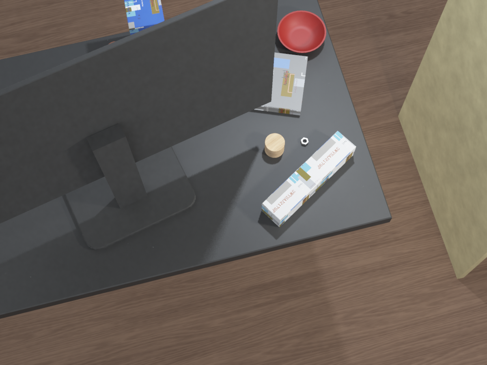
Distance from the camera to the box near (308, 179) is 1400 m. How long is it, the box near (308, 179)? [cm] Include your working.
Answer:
1400 m can't be right, so I'll go by the picture.
Distance ≈ 139.5 cm
Edge pixels: (268, 217), (348, 139)
Apparent span = √((348 - 268)² + (217 - 139)²) = 112 px
Focal length ≈ 750 px
True span = distance × apparent span / focal length = 139.5 × 112 / 750 = 20.8 cm
